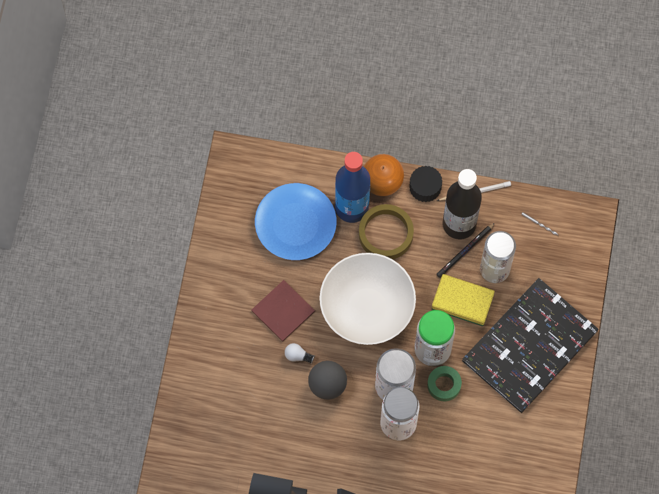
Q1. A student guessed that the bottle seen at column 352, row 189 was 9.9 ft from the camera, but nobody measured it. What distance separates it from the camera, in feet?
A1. 12.3 ft

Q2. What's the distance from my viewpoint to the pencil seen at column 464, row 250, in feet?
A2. 12.7 ft

